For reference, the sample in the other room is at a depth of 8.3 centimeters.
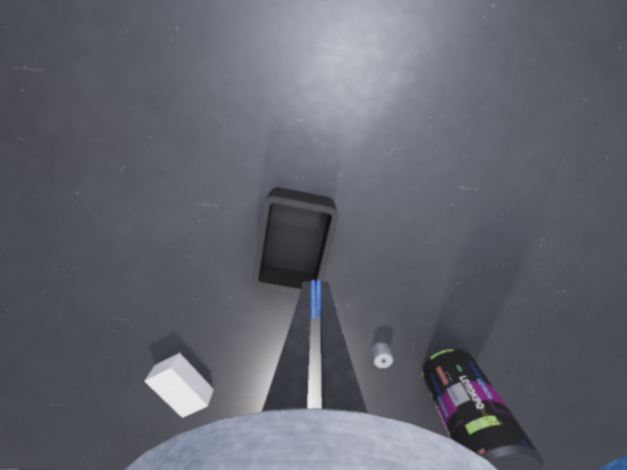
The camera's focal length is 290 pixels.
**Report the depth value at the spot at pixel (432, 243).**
30.9 centimeters

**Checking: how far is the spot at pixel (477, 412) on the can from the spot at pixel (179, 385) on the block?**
32.1 centimeters

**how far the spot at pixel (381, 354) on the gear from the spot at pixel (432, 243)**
14.1 centimeters

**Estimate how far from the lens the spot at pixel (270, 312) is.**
33.8 centimeters

